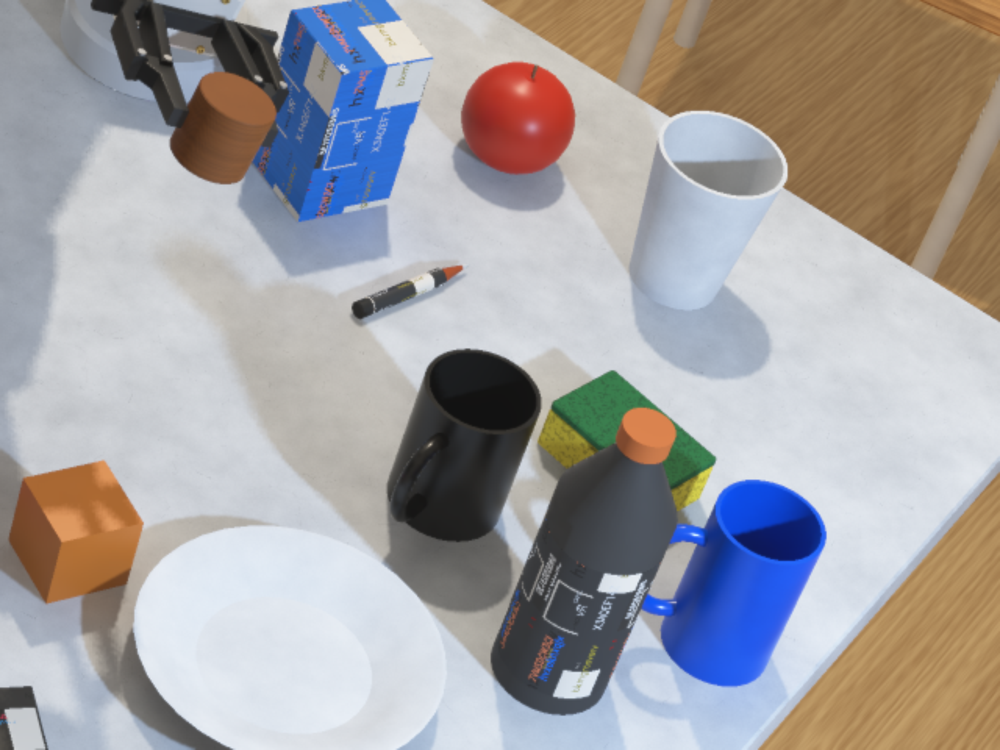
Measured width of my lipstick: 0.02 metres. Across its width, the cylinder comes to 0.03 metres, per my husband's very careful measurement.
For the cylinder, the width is 0.03 metres.
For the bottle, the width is 0.05 metres.
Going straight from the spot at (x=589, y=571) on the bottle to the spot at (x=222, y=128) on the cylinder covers 0.24 metres.
